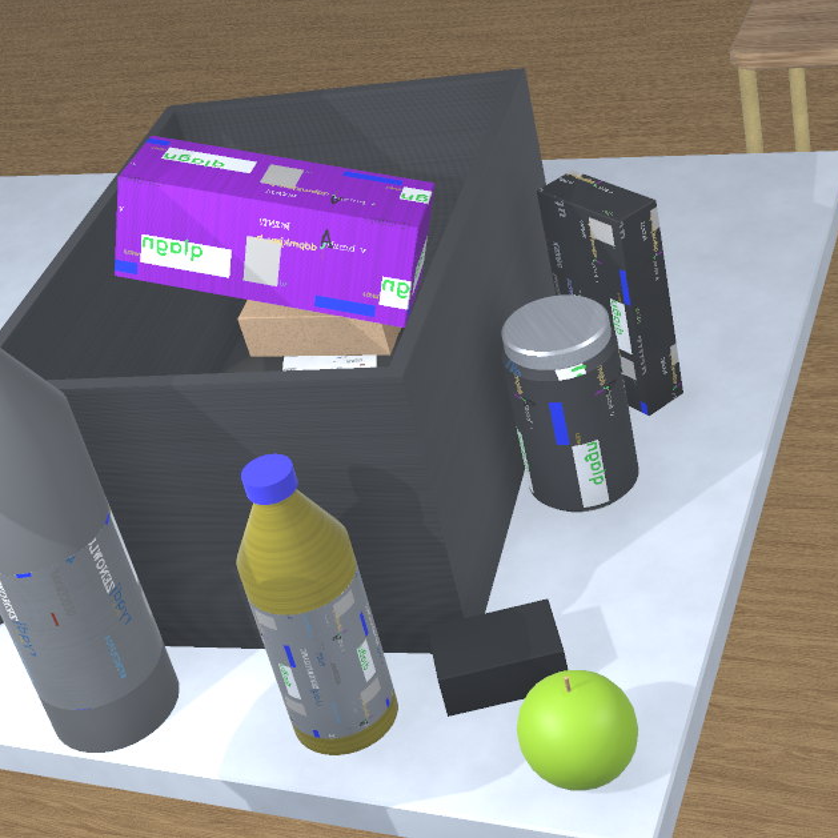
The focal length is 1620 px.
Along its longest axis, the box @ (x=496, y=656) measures 0.078 m.
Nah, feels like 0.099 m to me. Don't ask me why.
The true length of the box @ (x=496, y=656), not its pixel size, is 0.078 m.
